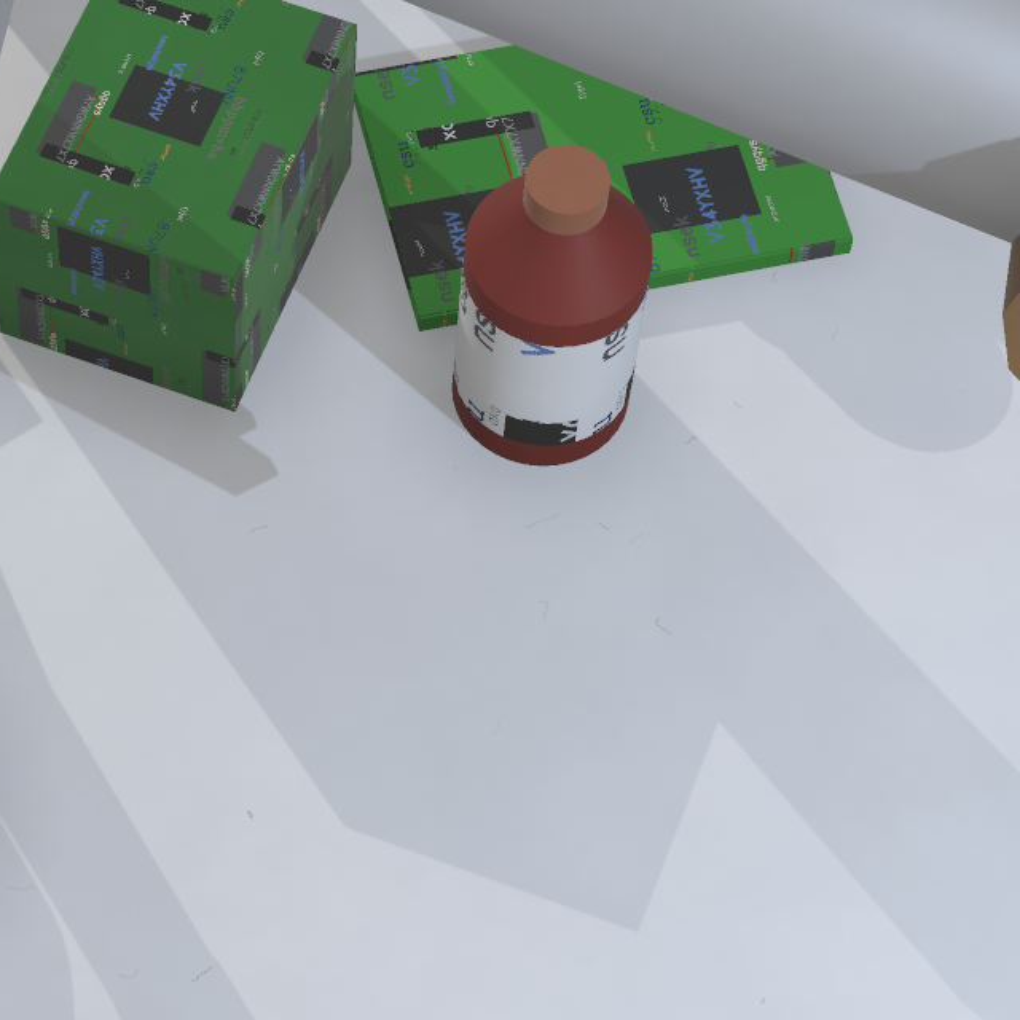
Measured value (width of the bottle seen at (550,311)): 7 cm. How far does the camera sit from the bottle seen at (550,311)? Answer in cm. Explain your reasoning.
True size: about 7.0 cm, as given
Edges: (461, 295), (643, 315)
Apparent size = sqrt((643 - 461)^2 + (315 - 295)^2) = 183 px
Focal length: about 3930 px
Distance = focal length * true size / apparent size = 3930 * 7.0 / 183 = 150.3 cm
